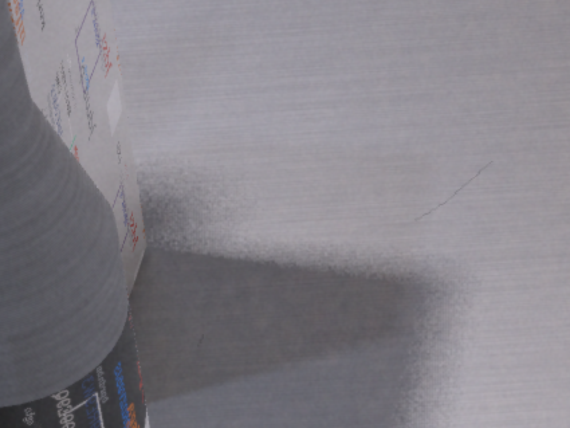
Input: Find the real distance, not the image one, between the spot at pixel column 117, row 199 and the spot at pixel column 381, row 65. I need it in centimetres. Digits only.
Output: 13.5
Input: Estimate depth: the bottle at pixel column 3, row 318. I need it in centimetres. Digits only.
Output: 53.2
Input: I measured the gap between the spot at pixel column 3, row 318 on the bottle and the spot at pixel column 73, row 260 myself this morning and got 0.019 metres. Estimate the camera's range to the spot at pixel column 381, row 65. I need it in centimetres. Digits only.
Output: 75.4
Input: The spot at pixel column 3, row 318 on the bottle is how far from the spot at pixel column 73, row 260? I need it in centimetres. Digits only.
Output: 1.9
